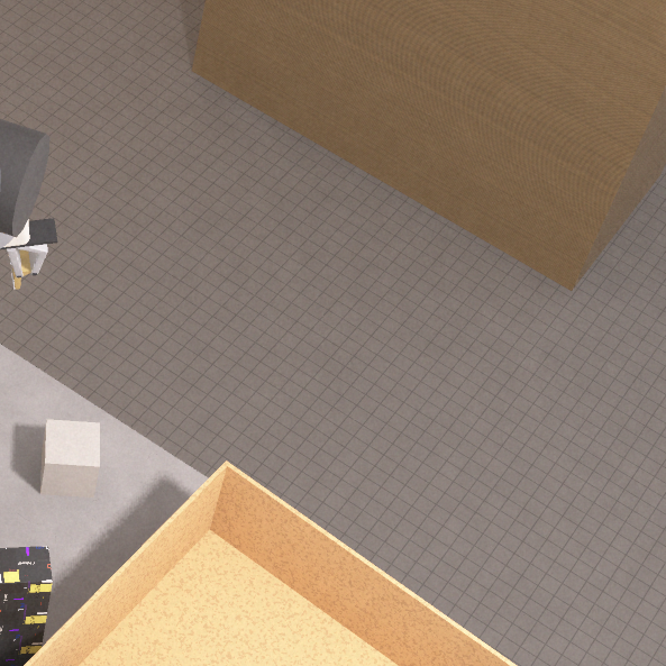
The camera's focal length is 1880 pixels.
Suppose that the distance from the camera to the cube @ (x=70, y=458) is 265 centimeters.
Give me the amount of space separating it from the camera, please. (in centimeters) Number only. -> 265
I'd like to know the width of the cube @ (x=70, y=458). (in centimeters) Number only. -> 8
